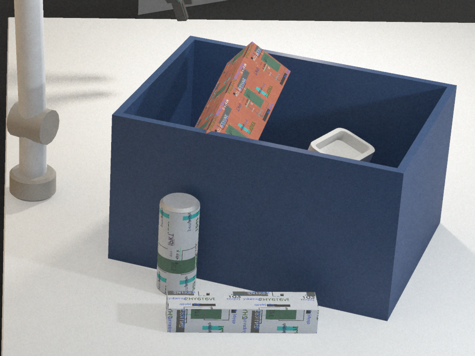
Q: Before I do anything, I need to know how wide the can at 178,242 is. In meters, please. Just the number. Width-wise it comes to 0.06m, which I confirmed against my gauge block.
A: 0.06
